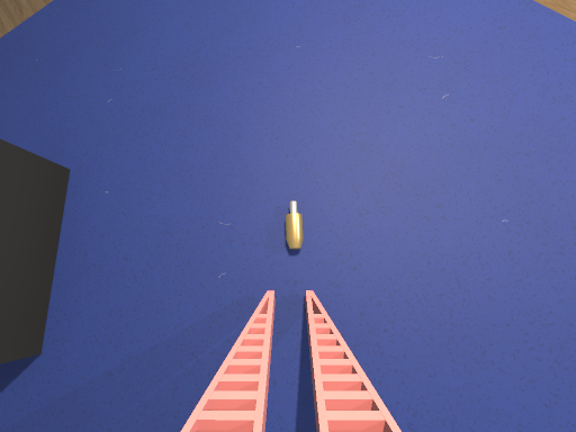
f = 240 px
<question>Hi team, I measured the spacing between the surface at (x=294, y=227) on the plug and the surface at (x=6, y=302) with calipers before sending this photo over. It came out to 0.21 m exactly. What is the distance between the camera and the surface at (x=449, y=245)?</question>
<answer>0.159 m.</answer>
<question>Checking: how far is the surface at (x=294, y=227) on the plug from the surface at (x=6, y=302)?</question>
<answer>0.21 m.</answer>
